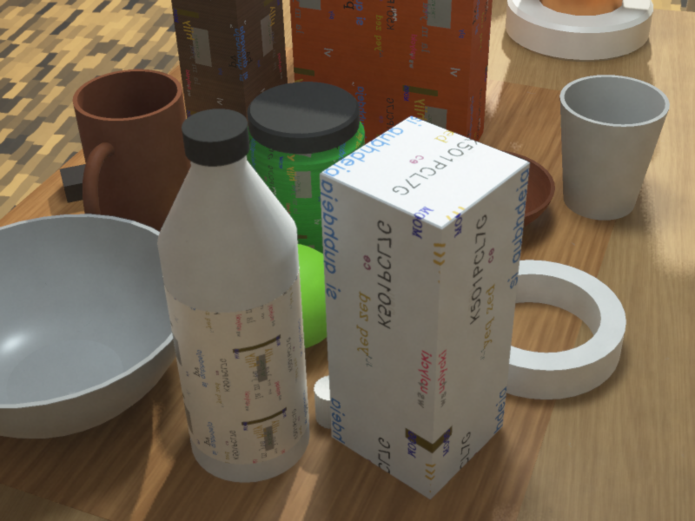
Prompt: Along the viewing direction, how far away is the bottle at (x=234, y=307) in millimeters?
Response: It's 485 millimeters away.

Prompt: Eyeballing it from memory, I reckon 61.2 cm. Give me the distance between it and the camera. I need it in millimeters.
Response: I'd estimate 485 millimeters.

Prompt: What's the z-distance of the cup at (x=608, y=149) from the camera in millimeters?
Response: I'd say 706 millimeters.

